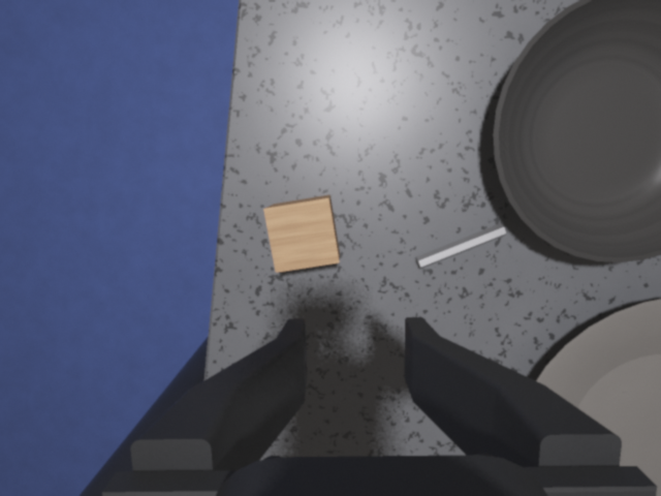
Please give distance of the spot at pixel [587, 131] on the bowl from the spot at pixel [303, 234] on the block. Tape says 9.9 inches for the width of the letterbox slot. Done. around 7.2 inches
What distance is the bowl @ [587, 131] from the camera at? around 10.8 inches
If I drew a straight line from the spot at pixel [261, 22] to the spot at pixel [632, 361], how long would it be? around 12.7 inches
